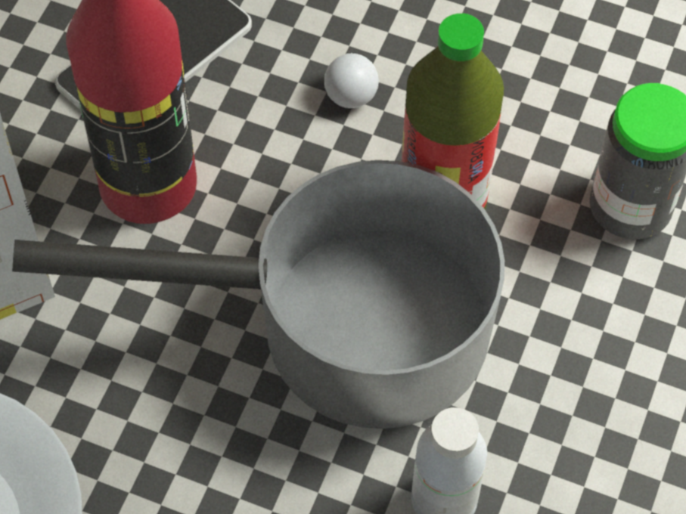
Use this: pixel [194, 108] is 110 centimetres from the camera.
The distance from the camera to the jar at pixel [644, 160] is 97.7 centimetres.
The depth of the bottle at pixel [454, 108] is 94 centimetres.
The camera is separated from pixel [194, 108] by 110 centimetres.
